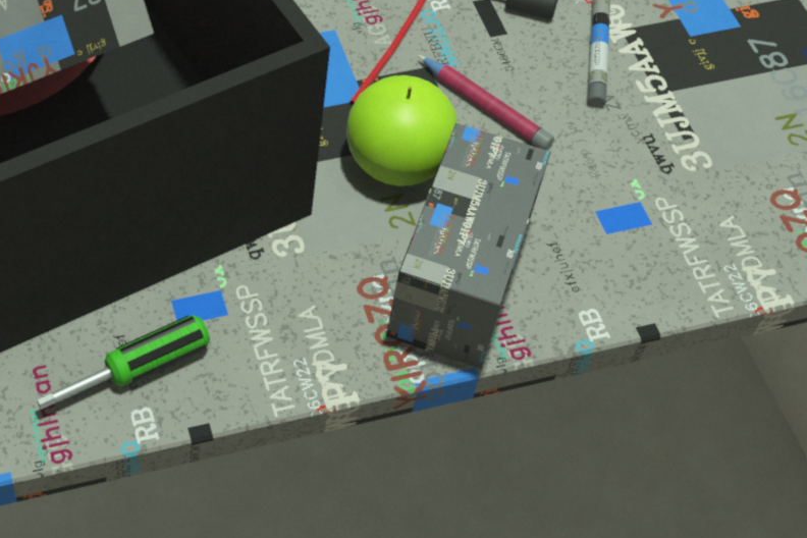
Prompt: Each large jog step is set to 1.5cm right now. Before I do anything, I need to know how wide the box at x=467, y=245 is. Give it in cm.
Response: 6cm.

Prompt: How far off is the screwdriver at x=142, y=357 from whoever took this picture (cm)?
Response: 92cm.

